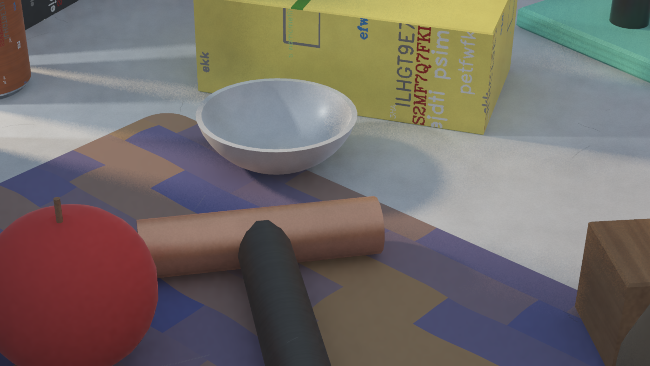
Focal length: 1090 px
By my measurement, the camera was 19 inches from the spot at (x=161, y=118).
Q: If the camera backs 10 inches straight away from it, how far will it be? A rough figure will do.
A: 29 inches
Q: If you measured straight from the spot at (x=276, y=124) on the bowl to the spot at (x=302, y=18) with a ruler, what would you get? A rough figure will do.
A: about 2 inches
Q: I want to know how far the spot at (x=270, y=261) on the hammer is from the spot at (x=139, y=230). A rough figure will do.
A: about 2 inches
